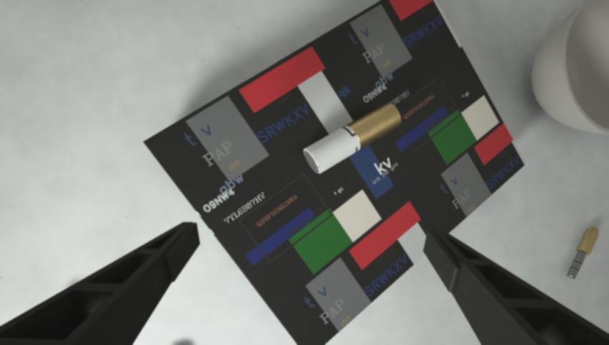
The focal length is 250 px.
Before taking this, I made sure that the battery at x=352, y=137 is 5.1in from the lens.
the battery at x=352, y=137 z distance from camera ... 5.1in
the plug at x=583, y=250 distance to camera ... 8.4in
